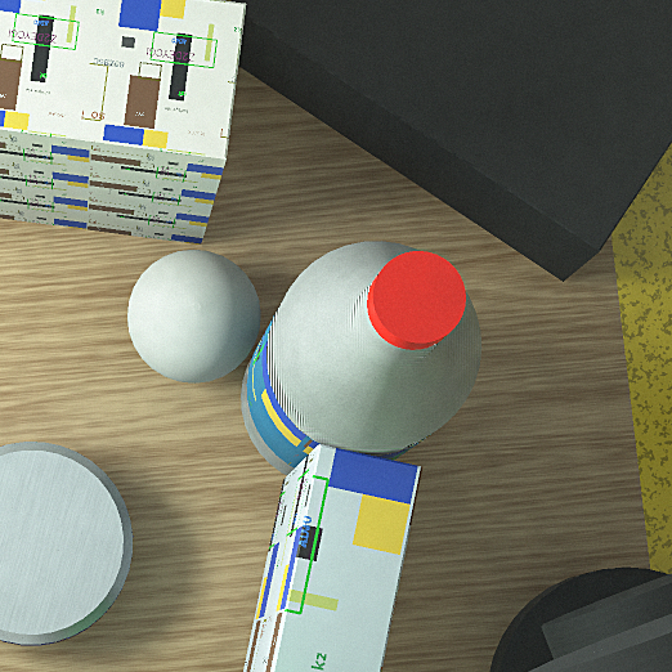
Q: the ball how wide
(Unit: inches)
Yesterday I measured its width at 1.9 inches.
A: 1.9 inches.
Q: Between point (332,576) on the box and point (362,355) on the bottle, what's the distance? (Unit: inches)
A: 3.5 inches.
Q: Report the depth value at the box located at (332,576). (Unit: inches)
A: 33.3 inches.
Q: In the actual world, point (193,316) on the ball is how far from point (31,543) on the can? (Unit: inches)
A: 4 inches.
